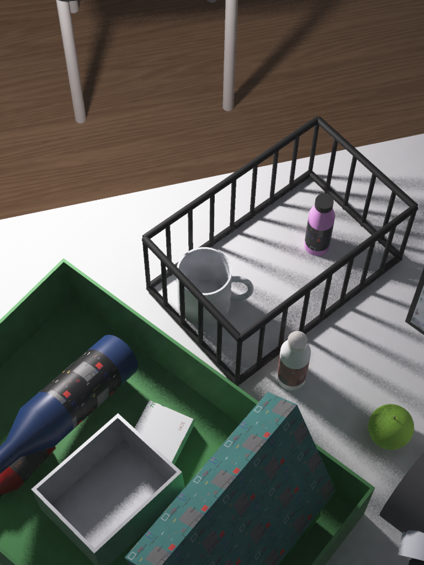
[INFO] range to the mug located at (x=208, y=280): 1.8 metres
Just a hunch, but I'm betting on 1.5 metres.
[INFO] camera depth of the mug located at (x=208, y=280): 1.8 metres
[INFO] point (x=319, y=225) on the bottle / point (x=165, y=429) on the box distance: 0.4 metres
